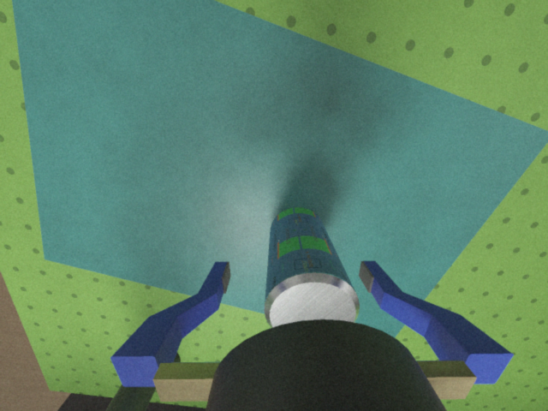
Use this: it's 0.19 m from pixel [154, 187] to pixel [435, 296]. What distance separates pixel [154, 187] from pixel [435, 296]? 0.19 m.
